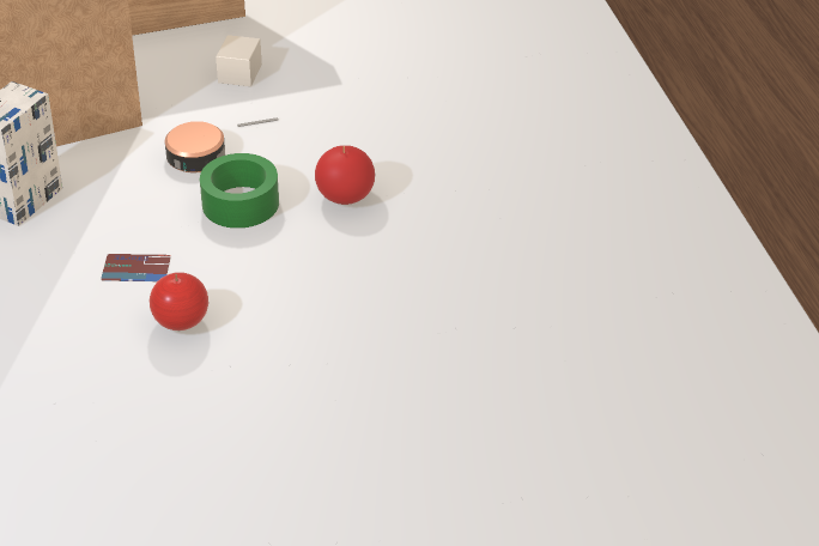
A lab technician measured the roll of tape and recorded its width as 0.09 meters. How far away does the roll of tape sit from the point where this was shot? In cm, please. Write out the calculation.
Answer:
Physical size = 9.0 cm (as stated)
Opposite edges: (201, 190), (278, 190)
Size in the image = 278 - 201 = 77 px
Focal length ≈ 1710 px
Depth = focal length × physical size / size in the image = 1710 × 9.0 / 77 = 199.9 cm
